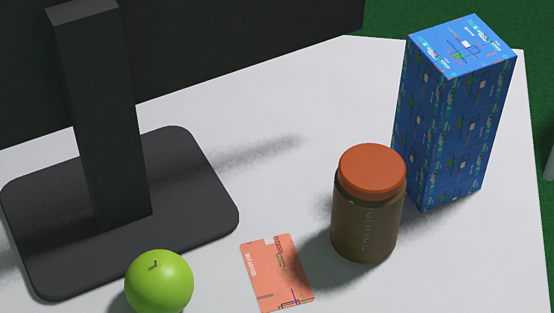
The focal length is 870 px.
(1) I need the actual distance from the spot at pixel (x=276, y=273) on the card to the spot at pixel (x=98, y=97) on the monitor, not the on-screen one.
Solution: around 25.3 cm
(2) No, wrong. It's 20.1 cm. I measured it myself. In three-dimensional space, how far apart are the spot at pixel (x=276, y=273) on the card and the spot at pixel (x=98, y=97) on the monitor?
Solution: 20.1 cm
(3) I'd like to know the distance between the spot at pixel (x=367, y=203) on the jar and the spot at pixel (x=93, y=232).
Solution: around 22.7 cm
